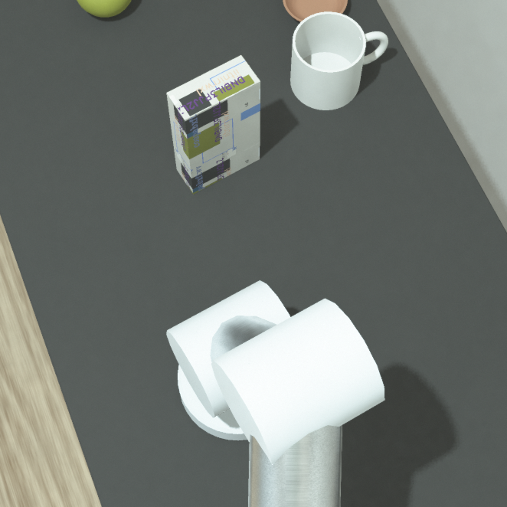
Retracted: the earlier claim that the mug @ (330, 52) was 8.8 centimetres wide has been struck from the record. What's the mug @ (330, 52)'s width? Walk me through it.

Distance from the camera: about 131.1 cm
Edge pixels: (292, 45), (360, 76)
Size in pixels = sqrt((360 - 292)^2 + (76 - 45)^2) = 75 px
Focal length: about 1060 px
Real size = distance from the camera * size in pixels / focal length = 131.1 * 75 / 1060 = 9.3 cm
